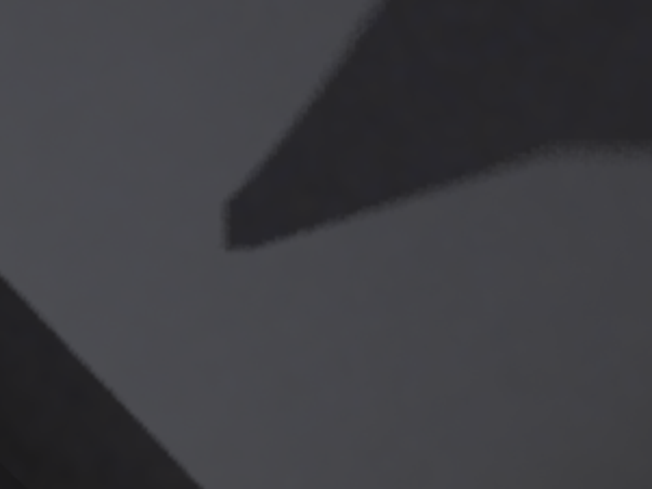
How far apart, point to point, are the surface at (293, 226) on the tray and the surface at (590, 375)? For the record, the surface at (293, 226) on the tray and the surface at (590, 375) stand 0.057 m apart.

0.057 m

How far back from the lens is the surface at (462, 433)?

0.171 m

